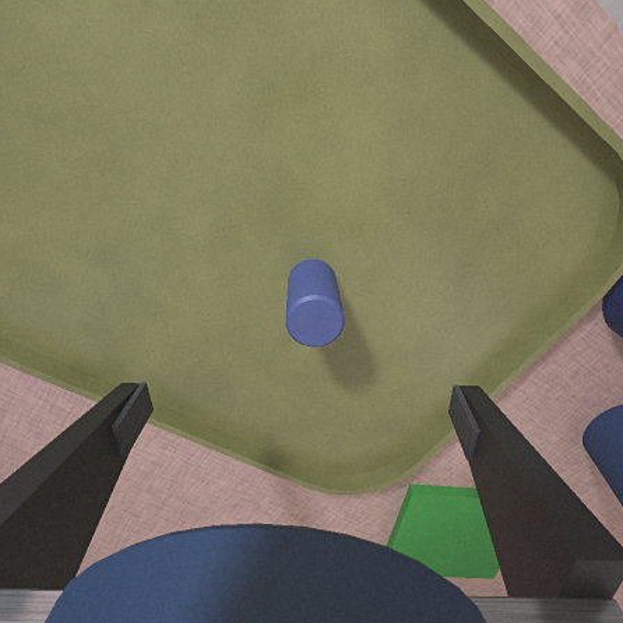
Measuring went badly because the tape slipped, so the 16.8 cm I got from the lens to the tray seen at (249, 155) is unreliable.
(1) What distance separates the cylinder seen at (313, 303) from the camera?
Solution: 16.4 cm
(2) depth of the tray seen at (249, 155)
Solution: 17.8 cm
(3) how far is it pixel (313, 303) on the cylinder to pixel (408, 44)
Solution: 11.8 cm
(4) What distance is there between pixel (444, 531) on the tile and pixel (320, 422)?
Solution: 15.1 cm
